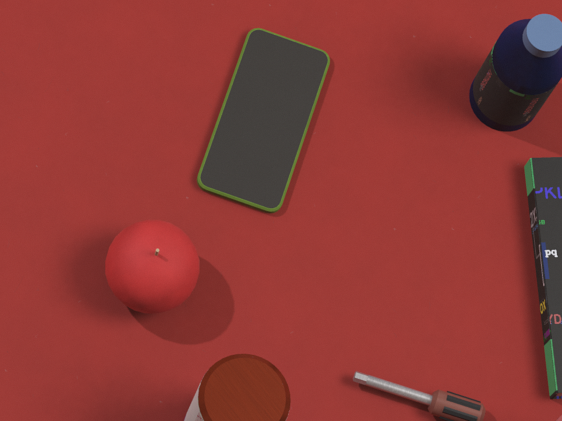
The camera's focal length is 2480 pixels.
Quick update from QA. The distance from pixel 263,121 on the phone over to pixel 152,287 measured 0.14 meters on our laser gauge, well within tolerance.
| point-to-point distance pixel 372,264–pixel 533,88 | 0.14 meters |
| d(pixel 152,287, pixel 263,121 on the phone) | 0.14 meters |
